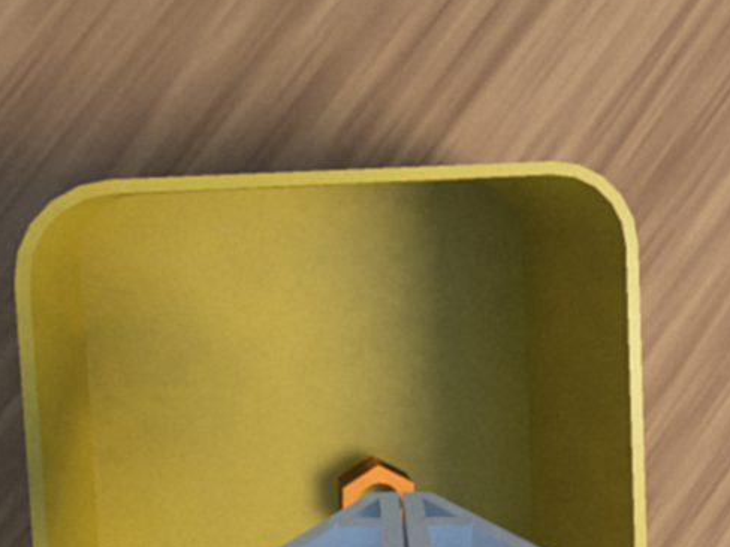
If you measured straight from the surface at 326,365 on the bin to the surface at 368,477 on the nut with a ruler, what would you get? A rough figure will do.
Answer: 3 centimeters
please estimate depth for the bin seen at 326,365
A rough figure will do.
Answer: 21 centimeters
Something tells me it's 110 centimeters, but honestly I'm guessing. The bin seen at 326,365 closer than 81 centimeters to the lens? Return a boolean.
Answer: true
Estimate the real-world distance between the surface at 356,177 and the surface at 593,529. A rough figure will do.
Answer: 9 centimeters
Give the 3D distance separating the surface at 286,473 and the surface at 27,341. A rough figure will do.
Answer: 8 centimeters
